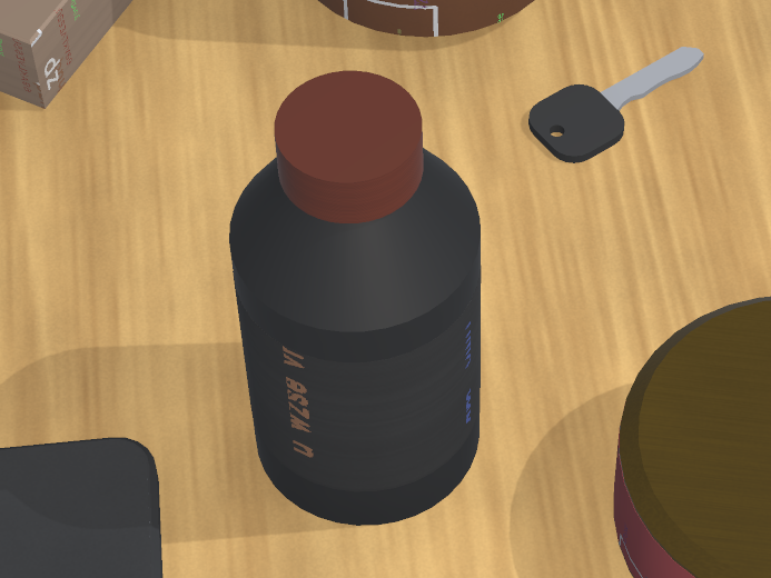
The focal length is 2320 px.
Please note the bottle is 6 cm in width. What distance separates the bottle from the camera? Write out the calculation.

Real span: about 6.0 cm, as given
Opposite edges: (236, 298), (480, 298)
Span in the image = 480 - 236 = 244 px
Distance from the camera = focal length * real span / span in the image = 2320 * 6.0 / 244 = 57.0 cm
